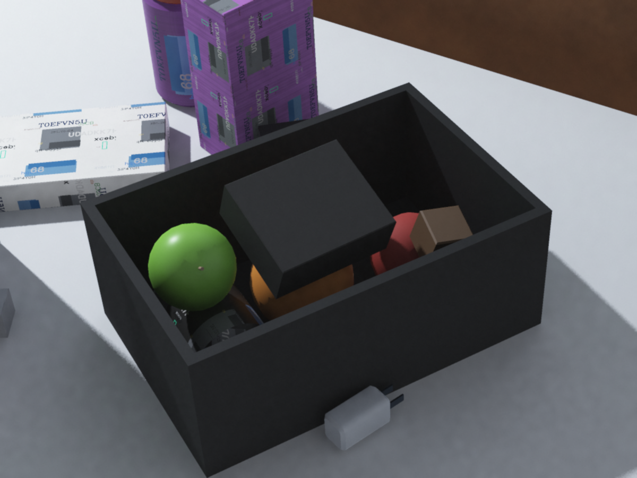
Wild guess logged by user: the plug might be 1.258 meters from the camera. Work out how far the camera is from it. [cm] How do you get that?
Real size ≈ 3.0 cm
Edges: (353, 397), (374, 430)
Size in the image = √((374 - 353)² + (430 - 397)²) = 39 px
Focal length ≈ 1260 px
Depth = focal length · real size / size in the image = 1260 · 3.0 / 39 = 96.9 cm
